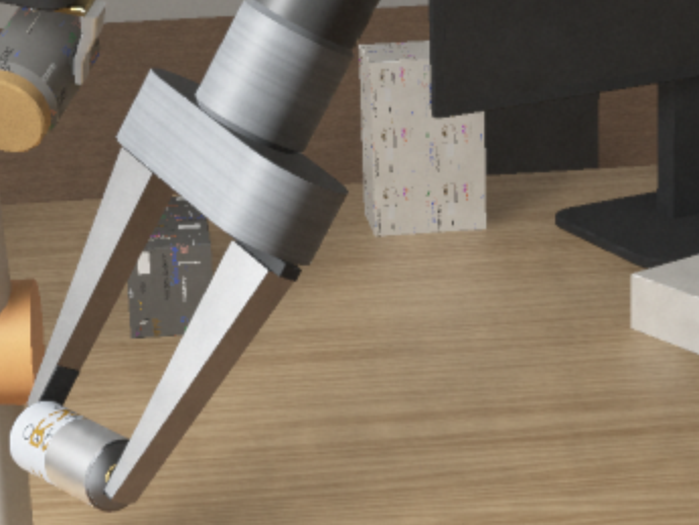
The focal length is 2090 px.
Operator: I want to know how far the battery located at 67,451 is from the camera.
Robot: About 90.3 centimeters.
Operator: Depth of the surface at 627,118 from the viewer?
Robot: About 473 centimeters.
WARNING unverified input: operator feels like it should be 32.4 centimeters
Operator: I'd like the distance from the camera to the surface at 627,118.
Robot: About 473 centimeters.
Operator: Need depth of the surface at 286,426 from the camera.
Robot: About 143.8 centimeters.
